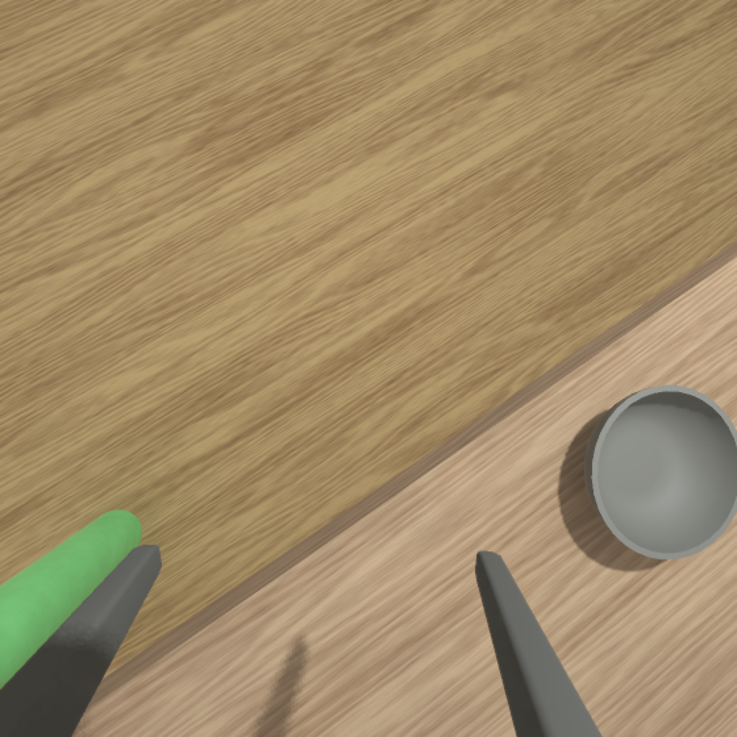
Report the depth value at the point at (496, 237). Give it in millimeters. Looks like 995 millimetres.
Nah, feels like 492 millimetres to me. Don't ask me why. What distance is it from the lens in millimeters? Close to 995 millimetres.
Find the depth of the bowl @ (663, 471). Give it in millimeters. It's 242 millimetres away.
